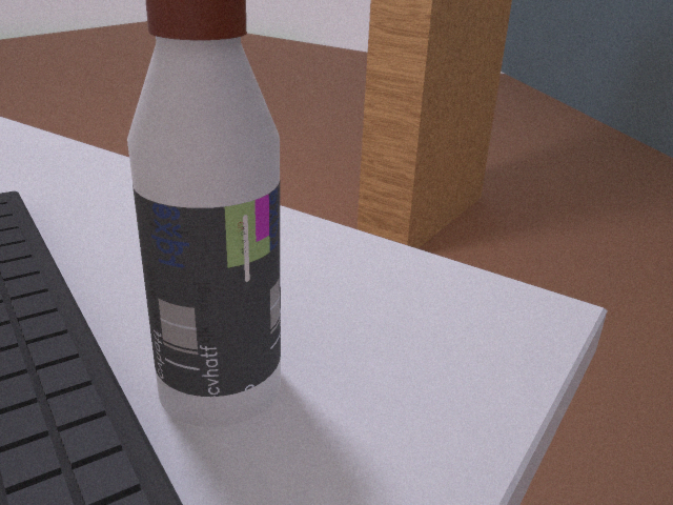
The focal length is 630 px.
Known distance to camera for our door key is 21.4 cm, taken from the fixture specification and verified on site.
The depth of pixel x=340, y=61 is 443.5 cm.
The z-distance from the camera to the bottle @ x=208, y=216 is 19.8 cm.
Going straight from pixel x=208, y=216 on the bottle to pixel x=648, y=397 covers 139.4 cm.
